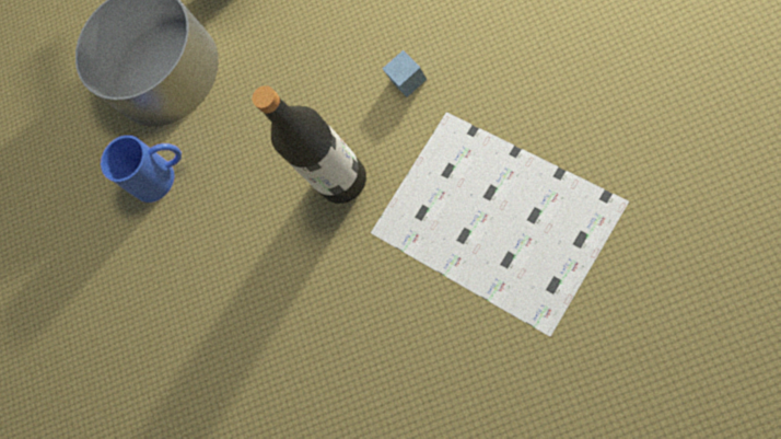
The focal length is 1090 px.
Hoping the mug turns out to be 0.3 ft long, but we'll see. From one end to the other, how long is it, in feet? About 0.4 ft.
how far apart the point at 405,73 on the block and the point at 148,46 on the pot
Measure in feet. About 1.6 ft.
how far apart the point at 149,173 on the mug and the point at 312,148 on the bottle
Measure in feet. About 1.1 ft.
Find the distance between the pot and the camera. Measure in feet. About 6 ft.
